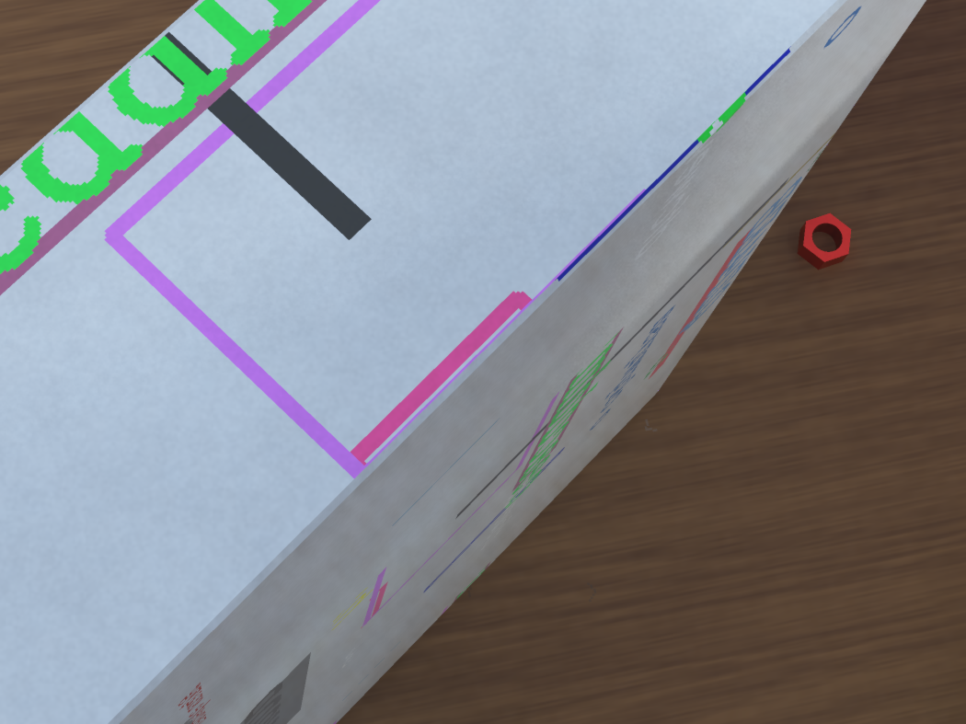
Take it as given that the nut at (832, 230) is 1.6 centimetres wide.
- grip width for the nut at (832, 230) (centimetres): 1.6
